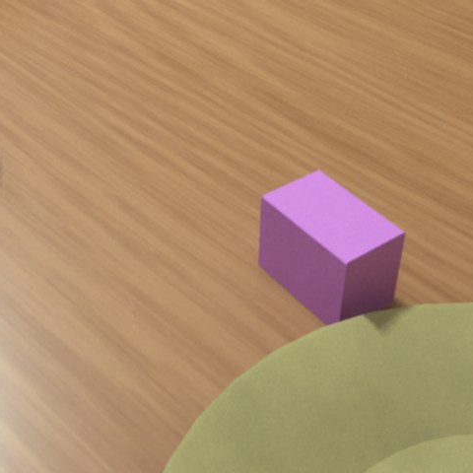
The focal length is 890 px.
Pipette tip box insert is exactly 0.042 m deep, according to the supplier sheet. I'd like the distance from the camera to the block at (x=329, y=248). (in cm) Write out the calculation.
Real size ≈ 4.4 cm
Opposite edges: (293, 295), (361, 202)
Size in pixels = √((361 - 293)² + (295 - 202)²) = 115 px
Depth = focal length · real size / size in pixels = 890 · 4.4 / 115 = 34.1 cm
